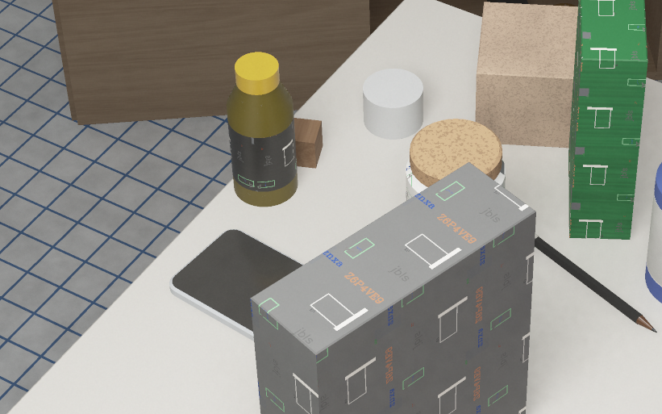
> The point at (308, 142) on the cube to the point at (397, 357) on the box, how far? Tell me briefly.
The distance is about 34.8 cm.
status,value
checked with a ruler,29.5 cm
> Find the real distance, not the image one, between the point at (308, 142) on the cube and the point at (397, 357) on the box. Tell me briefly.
It comes to 29.5 cm.
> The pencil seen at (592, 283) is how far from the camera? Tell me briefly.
It's 116.1 cm away.
